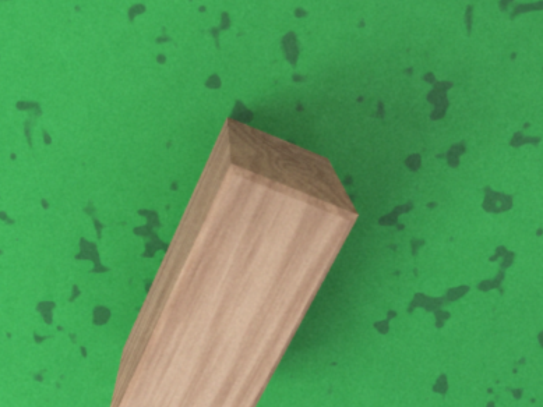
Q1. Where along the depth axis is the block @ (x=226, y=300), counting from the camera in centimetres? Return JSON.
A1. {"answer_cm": 13.8}

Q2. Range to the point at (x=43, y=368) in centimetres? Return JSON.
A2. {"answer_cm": 18.7}

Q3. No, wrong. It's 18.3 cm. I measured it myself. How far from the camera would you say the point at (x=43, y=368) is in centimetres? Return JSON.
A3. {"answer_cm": 18.3}

